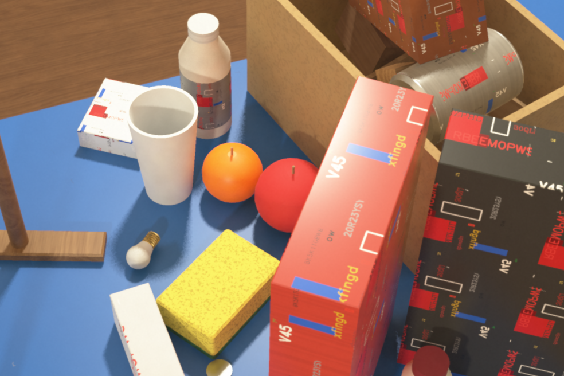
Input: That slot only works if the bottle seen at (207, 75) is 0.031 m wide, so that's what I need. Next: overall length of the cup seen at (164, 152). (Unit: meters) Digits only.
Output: 0.122
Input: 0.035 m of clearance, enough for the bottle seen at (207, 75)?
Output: No
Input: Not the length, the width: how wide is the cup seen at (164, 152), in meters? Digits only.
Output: 0.057
